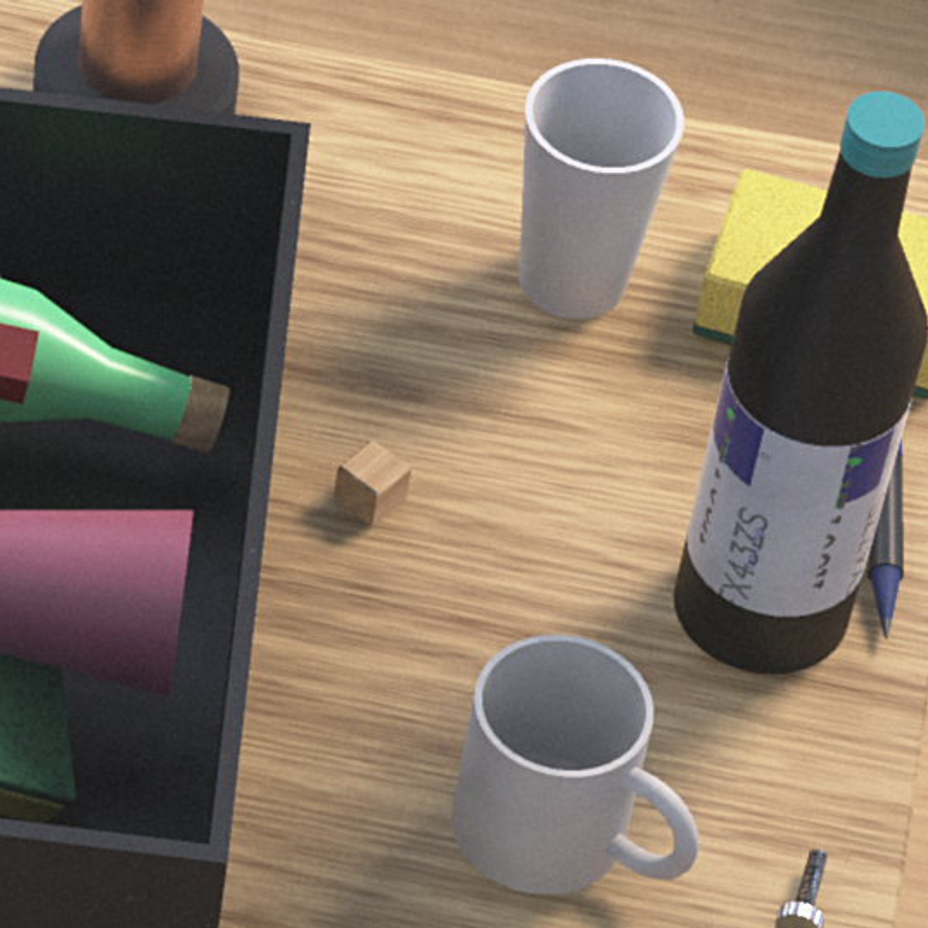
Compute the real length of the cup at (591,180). 0.4 feet.
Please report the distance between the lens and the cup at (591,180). 7.5 feet.
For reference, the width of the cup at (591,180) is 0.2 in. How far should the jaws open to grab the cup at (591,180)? That 0.2 in doesn't fit this picture. I'd estimate 0.2 feet.
